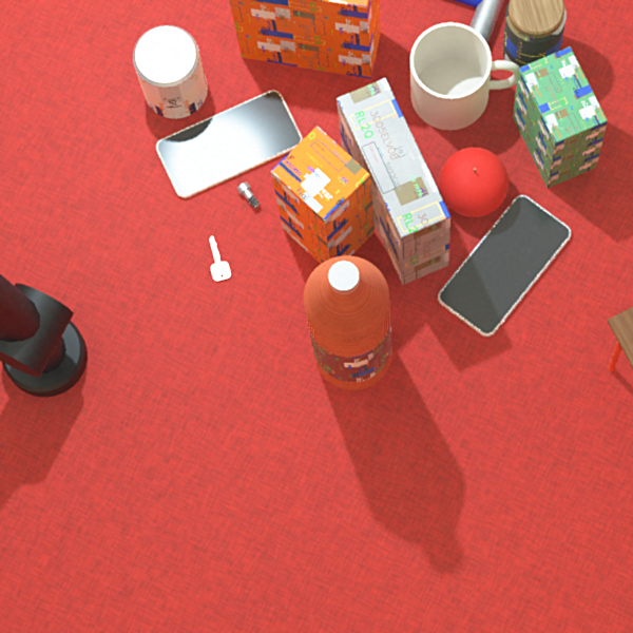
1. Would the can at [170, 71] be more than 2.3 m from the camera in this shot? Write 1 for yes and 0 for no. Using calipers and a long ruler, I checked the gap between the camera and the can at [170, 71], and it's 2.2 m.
0
